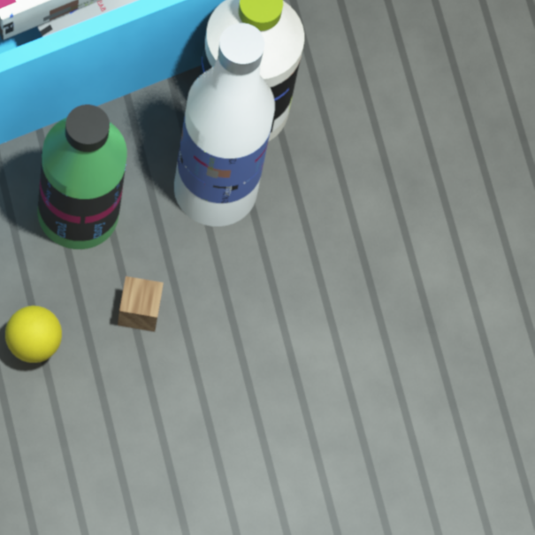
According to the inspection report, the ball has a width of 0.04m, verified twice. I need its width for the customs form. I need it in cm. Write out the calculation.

Real span = 4.0 cm, as given
So the width is 4.0 cm.
